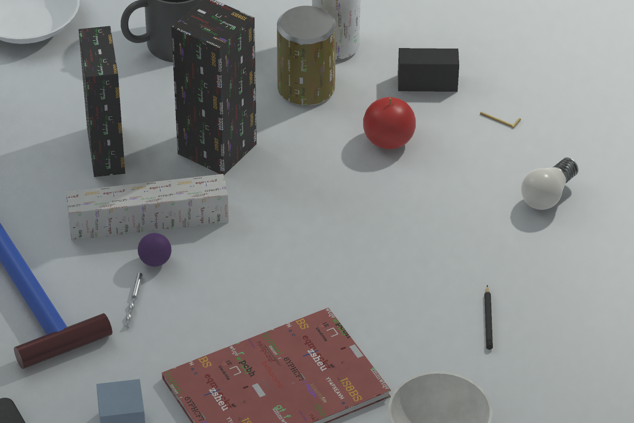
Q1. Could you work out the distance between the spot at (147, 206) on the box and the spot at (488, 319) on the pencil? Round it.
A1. 0.4 meters

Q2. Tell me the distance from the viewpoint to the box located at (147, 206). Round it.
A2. 2.7 meters

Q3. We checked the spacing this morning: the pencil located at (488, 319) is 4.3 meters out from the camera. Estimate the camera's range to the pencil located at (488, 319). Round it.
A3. 4.3 meters

